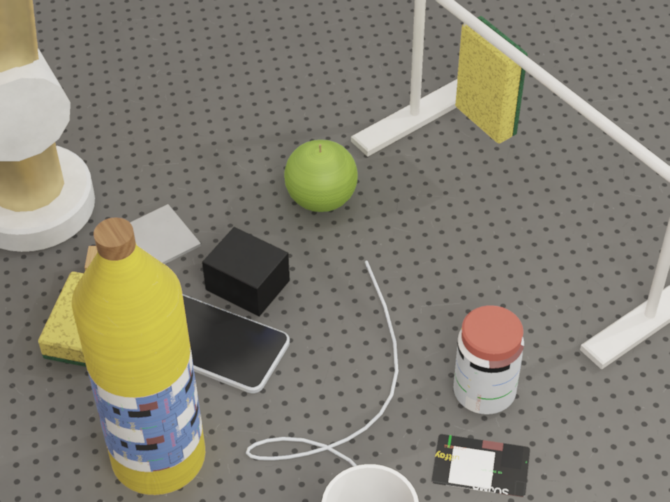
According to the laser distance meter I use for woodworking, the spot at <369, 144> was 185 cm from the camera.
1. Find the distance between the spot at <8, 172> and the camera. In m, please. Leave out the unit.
1.68
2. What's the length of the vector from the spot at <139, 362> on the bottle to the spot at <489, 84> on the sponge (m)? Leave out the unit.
0.625
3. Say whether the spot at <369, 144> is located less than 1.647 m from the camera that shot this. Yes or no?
no
